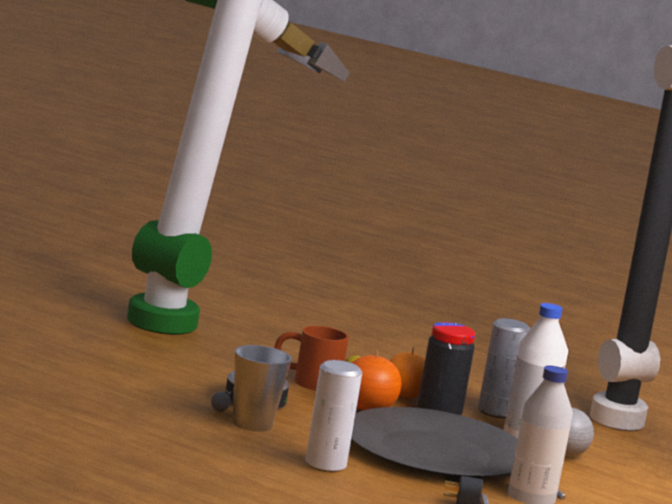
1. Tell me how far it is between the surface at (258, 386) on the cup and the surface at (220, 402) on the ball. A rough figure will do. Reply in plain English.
Straight-line distance, the surface at (258, 386) on the cup to the surface at (220, 402) on the ball: 0.1 meters.
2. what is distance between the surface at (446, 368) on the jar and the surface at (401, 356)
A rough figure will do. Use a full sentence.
Measured in 3D, the distance from the surface at (446, 368) on the jar to the surface at (401, 356) is 0.1 meters.
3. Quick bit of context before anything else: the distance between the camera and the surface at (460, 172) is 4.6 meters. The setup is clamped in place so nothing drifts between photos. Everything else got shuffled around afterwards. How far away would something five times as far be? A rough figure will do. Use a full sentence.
That comes to 23 meters.
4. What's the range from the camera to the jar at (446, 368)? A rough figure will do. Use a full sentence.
The distance from the camera to the jar at (446, 368) is 2.9 meters.
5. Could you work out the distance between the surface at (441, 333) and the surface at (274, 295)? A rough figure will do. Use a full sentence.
A straight line from the surface at (441, 333) to the surface at (274, 295) would be 0.6 meters long.
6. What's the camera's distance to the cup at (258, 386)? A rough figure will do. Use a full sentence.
The depth of the cup at (258, 386) is 2.7 meters.
